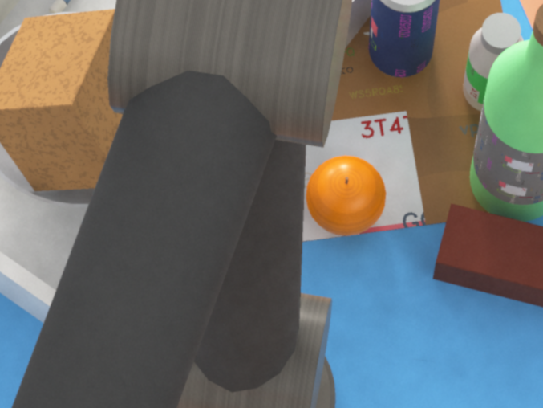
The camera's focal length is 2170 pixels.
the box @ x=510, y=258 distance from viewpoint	168.4 cm.
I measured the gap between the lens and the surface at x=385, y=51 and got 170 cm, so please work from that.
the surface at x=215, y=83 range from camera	107 cm.
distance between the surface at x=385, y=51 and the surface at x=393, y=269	17.1 cm.
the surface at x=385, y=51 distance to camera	170 cm.
